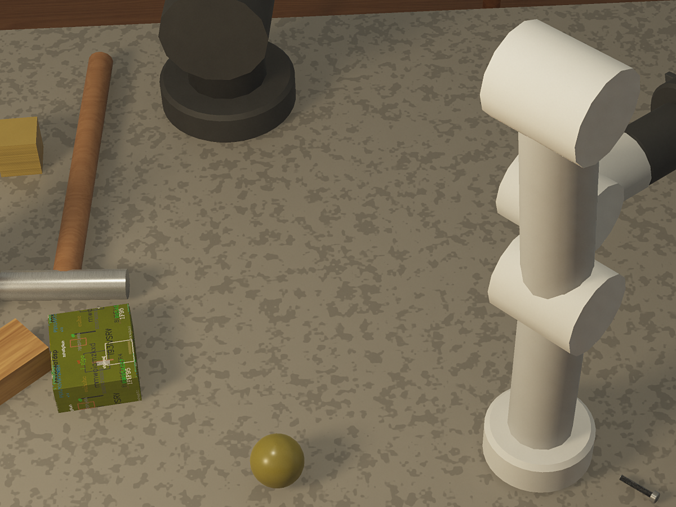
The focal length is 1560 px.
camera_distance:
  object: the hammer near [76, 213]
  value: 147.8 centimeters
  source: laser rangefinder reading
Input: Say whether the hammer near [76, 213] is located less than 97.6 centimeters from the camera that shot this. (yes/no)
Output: No.
